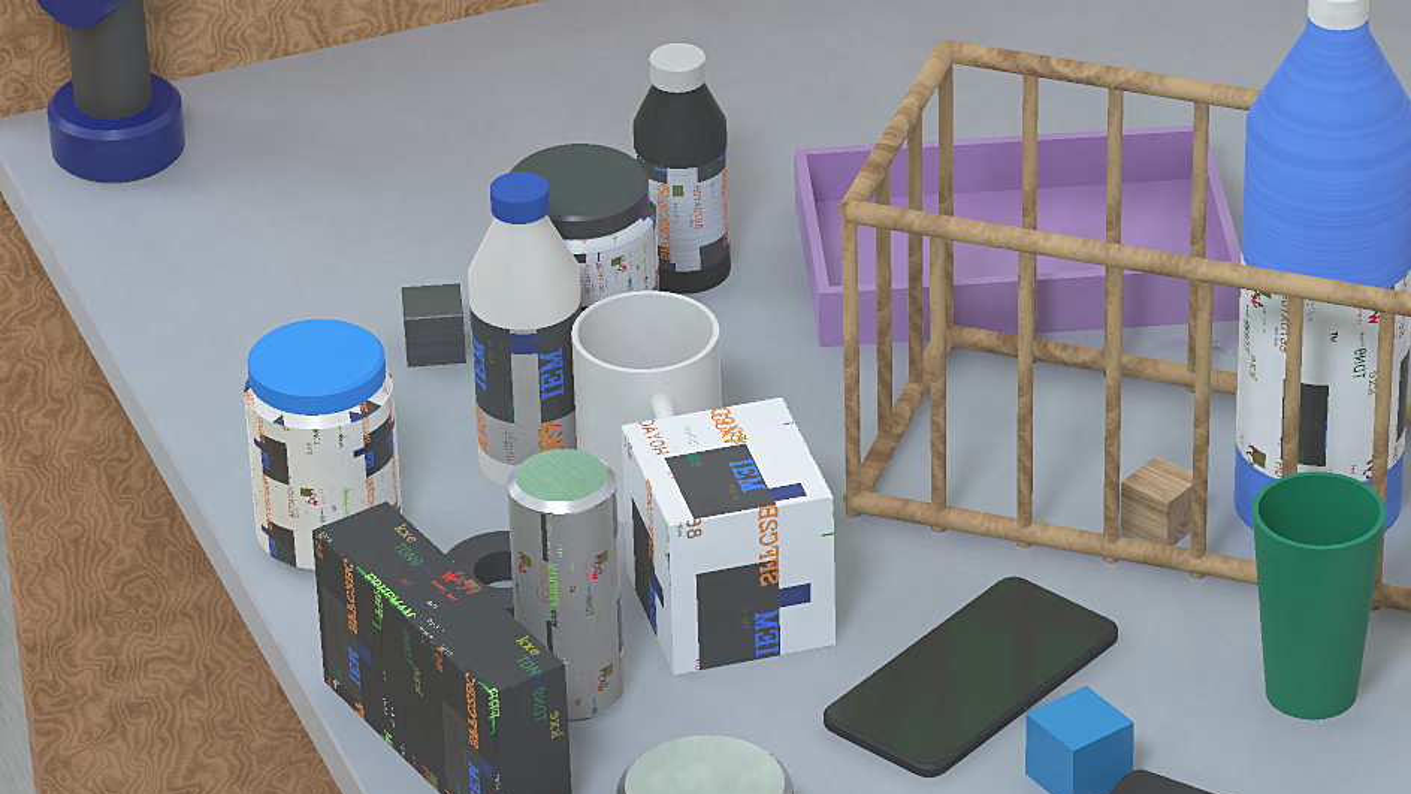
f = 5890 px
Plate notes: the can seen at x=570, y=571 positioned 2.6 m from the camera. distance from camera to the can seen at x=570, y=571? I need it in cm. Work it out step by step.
Depth = 260.0 cm (as stated)
There's nothing to calculate: the depth is 260.0 cm.
